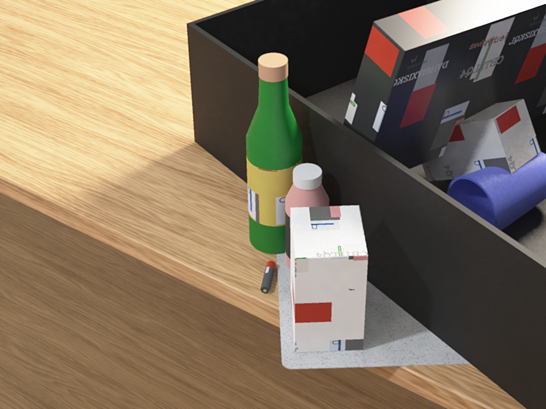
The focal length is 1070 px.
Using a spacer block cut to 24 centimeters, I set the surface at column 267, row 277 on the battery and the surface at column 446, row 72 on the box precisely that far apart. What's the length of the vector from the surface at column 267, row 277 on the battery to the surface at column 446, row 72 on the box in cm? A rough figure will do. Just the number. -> 24
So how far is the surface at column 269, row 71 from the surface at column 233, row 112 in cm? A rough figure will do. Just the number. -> 16
